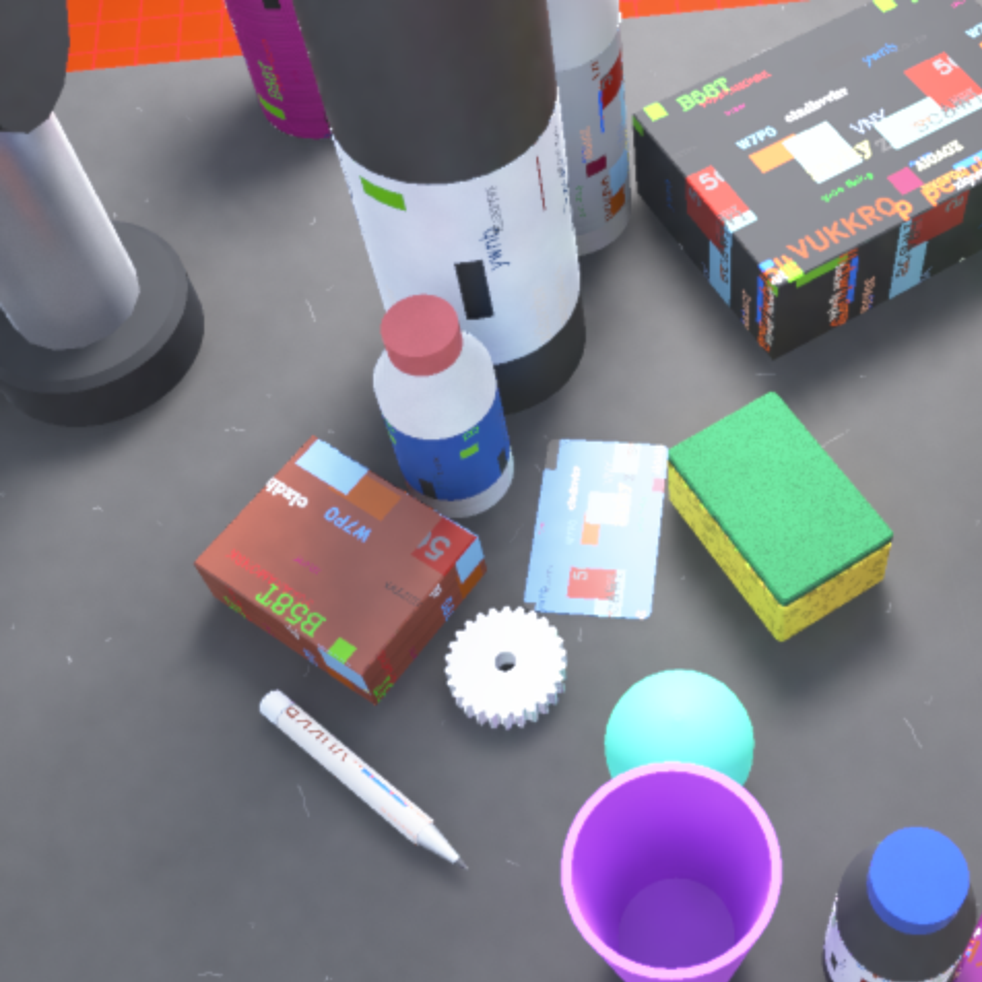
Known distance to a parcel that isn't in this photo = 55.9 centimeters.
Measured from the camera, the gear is 60.4 centimeters away.
